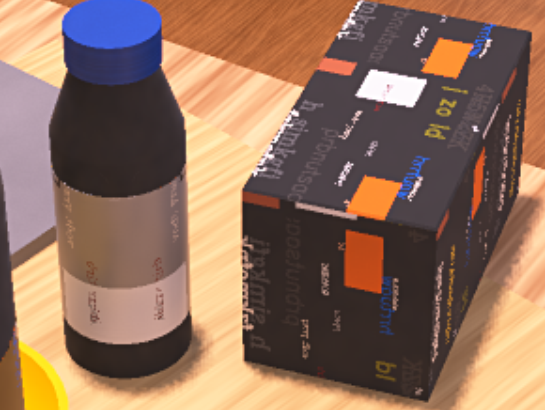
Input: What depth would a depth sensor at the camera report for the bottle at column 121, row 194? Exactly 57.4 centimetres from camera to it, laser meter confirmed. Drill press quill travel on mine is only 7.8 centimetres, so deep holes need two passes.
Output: 57.4 centimetres.
